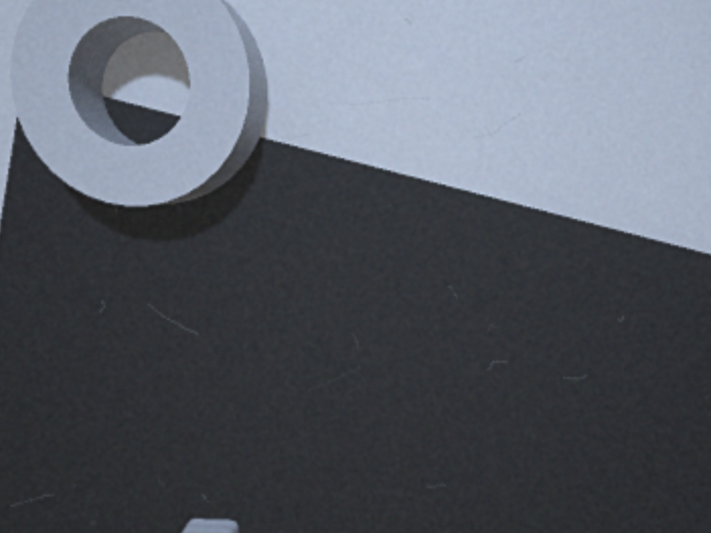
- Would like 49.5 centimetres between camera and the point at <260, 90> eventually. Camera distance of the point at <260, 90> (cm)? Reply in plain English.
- Its depth is about 19.7 centimetres.
